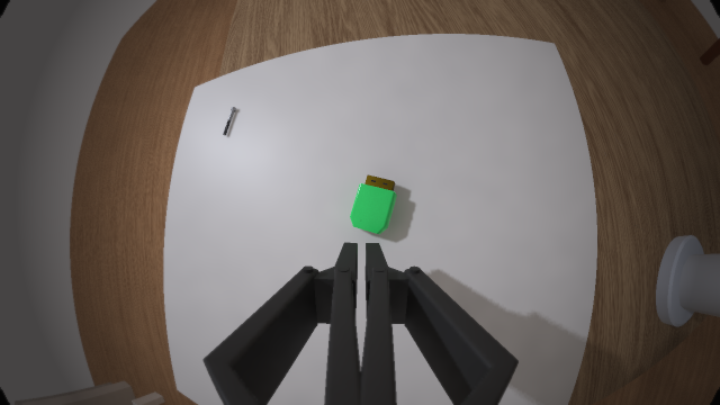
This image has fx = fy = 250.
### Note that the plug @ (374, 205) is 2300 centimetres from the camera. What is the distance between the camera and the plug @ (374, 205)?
That 2300 centimetres doesn't fit this picture. I'd estimate 17.2 centimetres.

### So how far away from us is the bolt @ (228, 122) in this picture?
23.4 centimetres

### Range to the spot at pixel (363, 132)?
19.6 centimetres

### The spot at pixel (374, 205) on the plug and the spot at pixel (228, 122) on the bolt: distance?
18.5 centimetres

